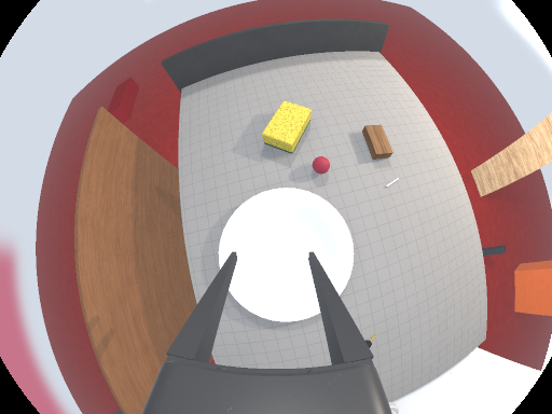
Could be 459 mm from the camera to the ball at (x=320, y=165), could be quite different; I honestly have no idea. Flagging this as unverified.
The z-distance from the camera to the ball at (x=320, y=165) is 361 mm.
